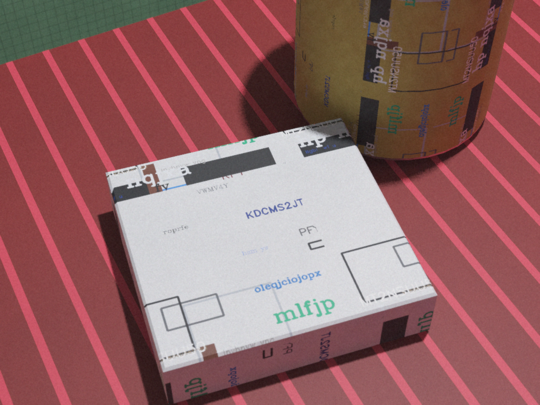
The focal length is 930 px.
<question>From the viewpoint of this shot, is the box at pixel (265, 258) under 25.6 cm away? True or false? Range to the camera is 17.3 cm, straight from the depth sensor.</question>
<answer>true</answer>
